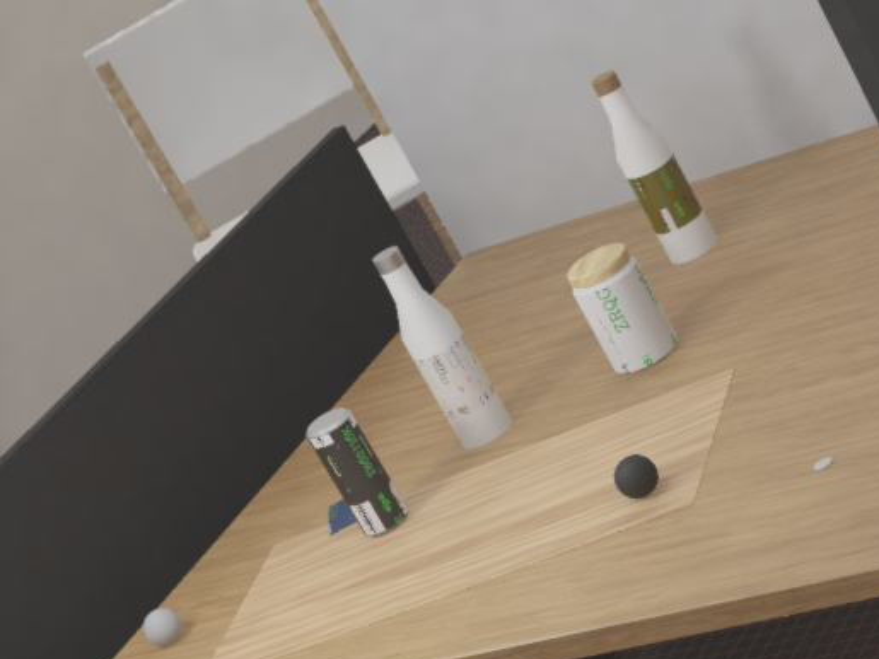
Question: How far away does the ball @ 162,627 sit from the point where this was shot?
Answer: 3.06m

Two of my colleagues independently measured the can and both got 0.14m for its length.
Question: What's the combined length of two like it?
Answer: 0.28m

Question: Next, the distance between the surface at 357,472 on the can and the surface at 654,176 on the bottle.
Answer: 0.54m

